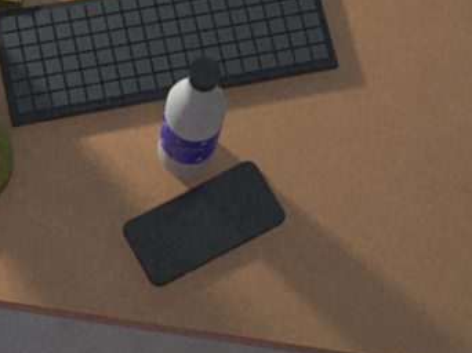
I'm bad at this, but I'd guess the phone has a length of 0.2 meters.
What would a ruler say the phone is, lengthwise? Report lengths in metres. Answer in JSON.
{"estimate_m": 0.16}

